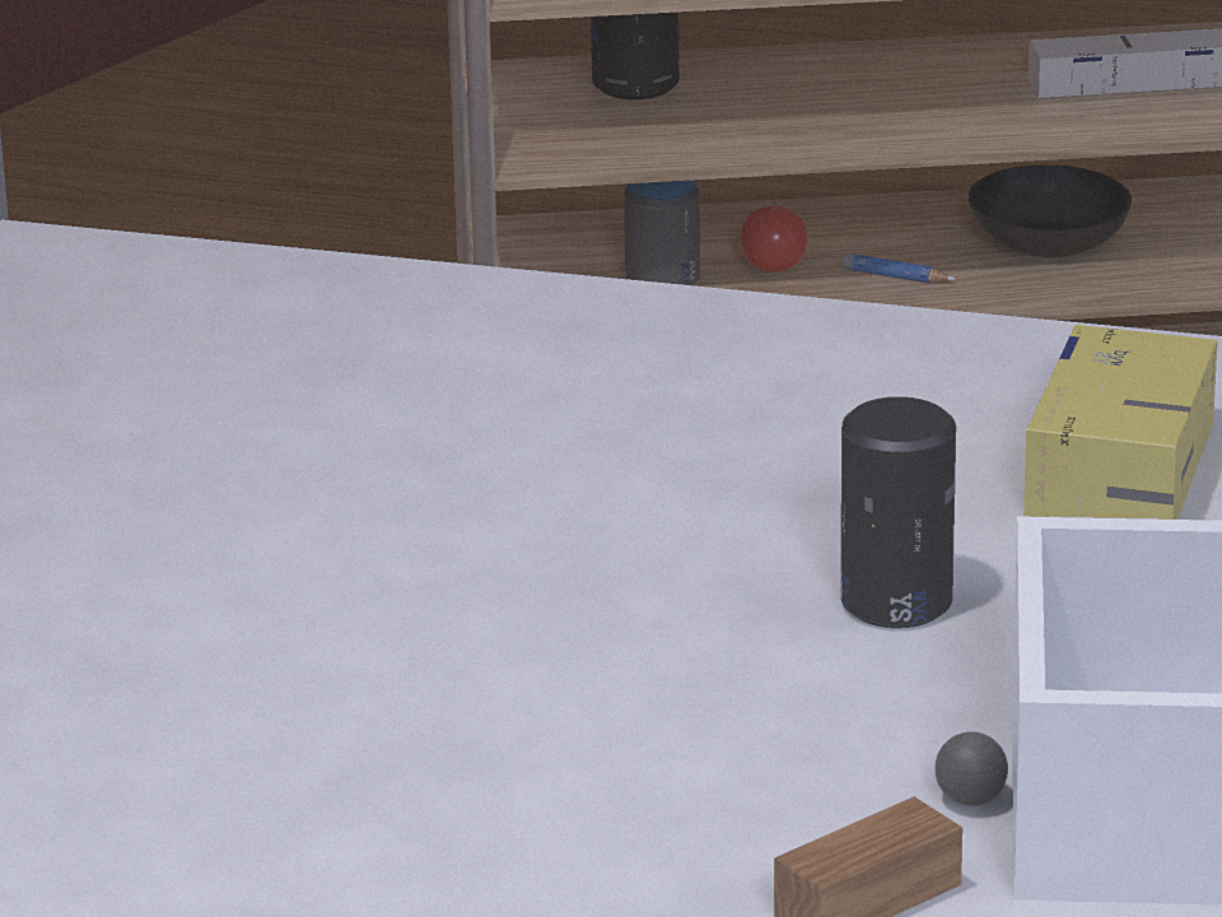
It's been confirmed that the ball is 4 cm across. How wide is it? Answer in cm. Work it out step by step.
Real size = 4.0 cm (as stated)
Answer: 4.0 cm
